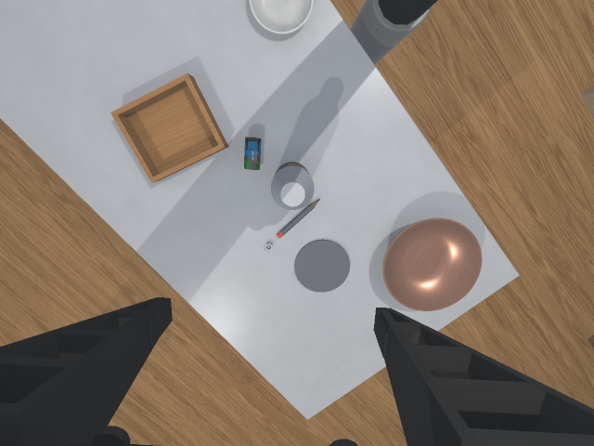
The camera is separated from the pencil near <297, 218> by 54.7 centimeters.
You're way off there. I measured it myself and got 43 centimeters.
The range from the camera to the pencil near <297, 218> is 43 centimeters.
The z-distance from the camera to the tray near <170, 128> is 40.3 centimeters.
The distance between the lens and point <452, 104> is 98.2 centimeters.
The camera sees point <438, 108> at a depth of 98.4 centimeters.
